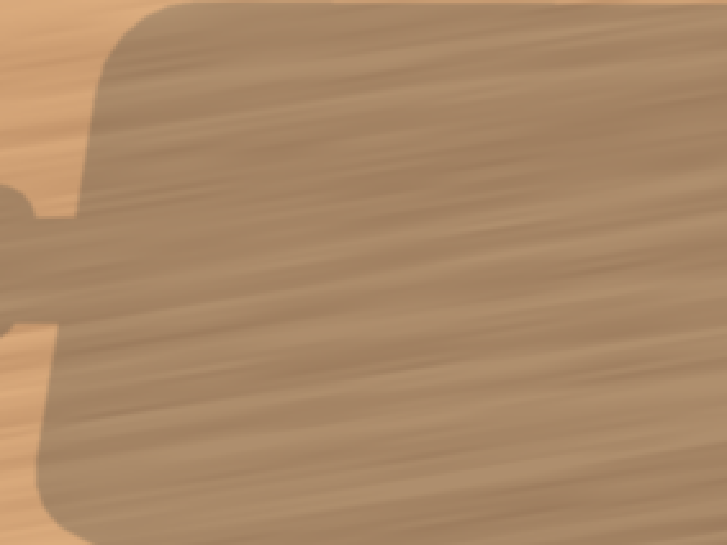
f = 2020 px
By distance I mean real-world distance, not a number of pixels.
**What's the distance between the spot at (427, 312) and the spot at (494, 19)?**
3.8 cm

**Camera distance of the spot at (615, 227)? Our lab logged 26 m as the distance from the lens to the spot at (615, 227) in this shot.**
I think there's been a mix-up: it looks like 26 cm, not 26 m.

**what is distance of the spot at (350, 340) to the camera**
25.7 cm

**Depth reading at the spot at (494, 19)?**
25.4 cm

